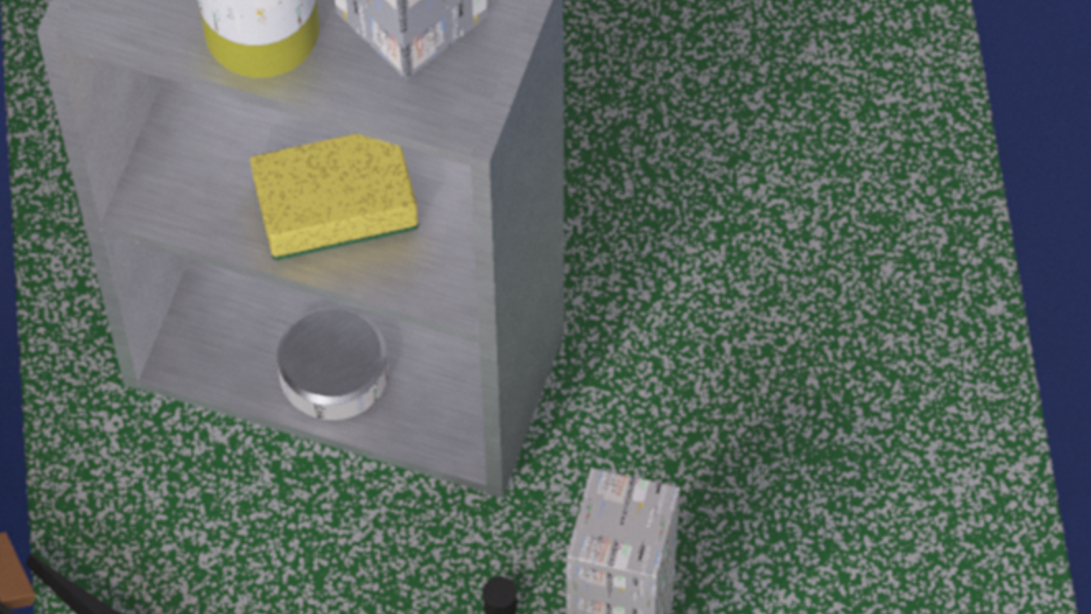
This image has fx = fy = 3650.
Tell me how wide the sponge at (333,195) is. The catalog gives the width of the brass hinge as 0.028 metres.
0.08 metres
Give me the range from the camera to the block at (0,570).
2.72 metres
